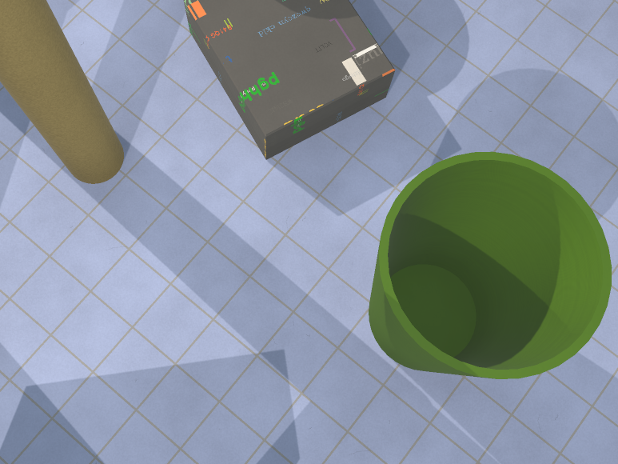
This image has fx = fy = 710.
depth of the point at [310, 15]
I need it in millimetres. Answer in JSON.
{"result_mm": 353}
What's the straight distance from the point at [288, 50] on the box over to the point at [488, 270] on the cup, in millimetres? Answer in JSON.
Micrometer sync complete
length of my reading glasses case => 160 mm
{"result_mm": 142}
